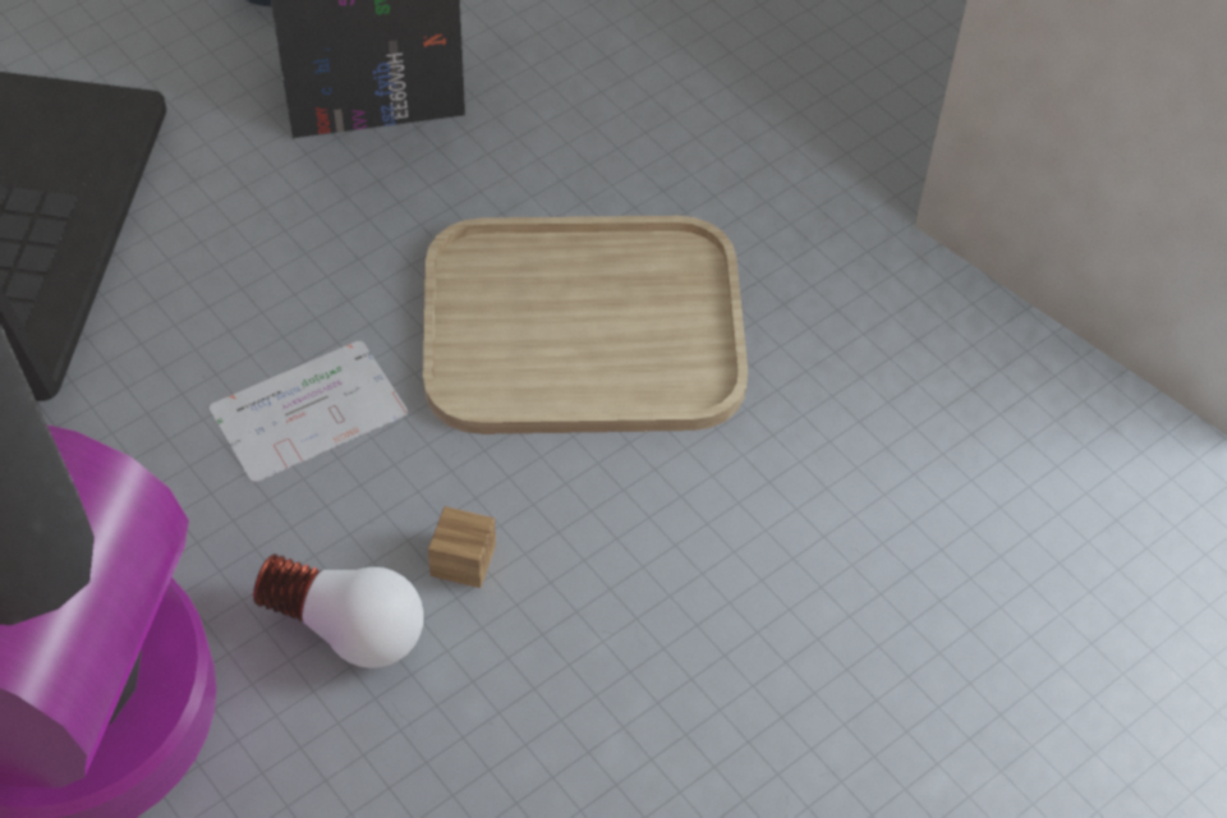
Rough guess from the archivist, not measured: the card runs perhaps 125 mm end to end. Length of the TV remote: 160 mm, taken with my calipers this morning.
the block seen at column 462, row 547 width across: 29 mm.
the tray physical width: 164 mm.
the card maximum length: 85 mm.
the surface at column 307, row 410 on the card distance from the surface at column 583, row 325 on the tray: 149 mm.
